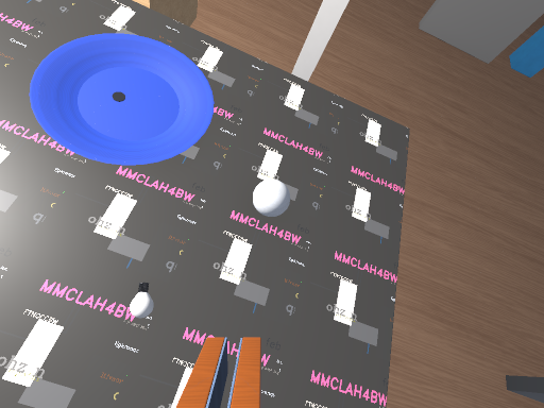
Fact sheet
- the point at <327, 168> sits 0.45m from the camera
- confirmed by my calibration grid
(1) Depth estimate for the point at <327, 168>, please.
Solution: 0.45m.
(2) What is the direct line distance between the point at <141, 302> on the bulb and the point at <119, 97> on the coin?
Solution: 0.256m.
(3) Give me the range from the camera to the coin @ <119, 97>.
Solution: 0.396m.
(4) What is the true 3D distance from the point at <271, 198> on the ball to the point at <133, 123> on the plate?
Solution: 0.195m.
